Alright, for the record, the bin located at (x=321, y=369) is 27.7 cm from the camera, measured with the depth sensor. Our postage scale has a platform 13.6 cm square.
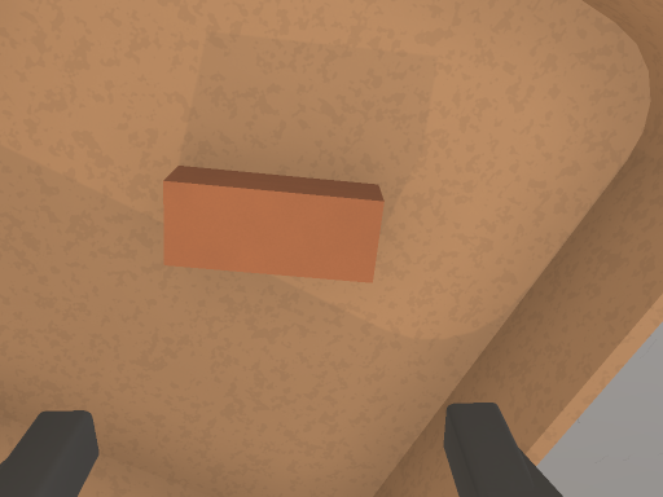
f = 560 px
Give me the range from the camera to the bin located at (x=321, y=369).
27.7 cm

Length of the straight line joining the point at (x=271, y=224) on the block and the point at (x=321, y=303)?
approximately 5.8 cm

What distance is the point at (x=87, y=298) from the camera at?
approximately 26 cm

